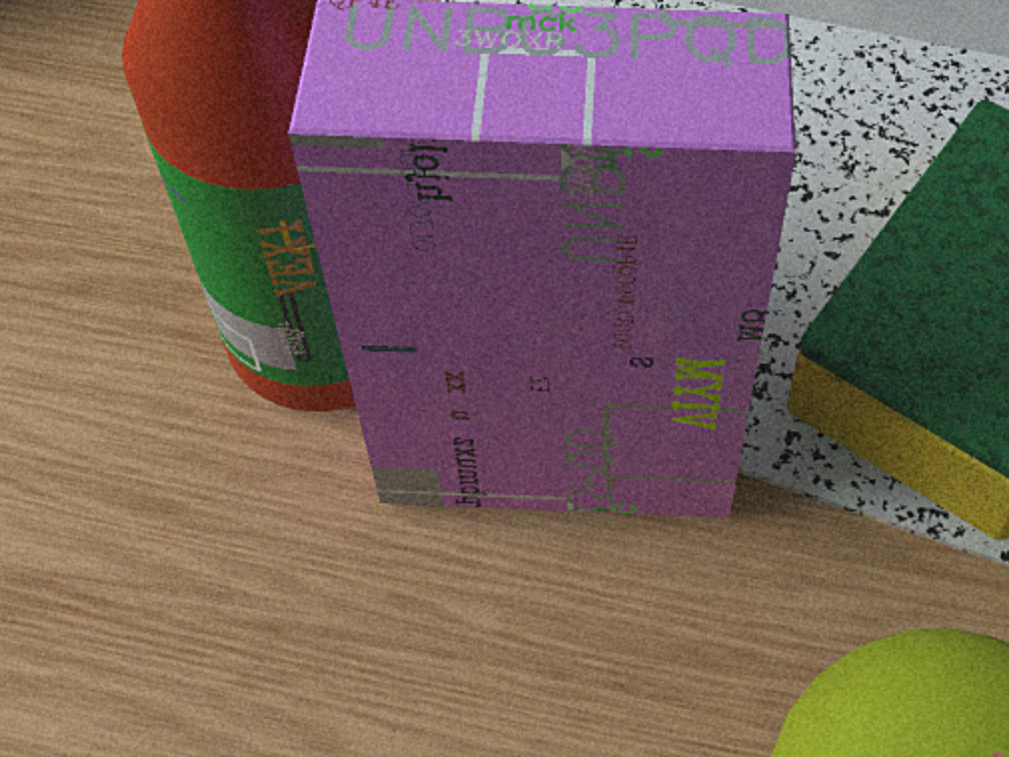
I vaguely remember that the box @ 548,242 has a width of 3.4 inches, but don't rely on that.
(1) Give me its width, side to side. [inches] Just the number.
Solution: 3.8
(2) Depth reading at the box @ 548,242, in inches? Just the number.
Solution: 12
